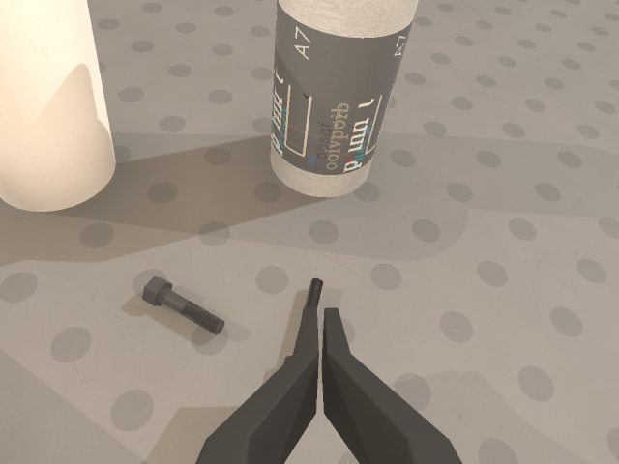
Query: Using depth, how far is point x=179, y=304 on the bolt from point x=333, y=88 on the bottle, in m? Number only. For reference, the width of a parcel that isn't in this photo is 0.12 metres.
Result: 0.096
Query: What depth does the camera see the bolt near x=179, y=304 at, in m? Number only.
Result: 0.159
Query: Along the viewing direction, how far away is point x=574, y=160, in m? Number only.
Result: 0.242
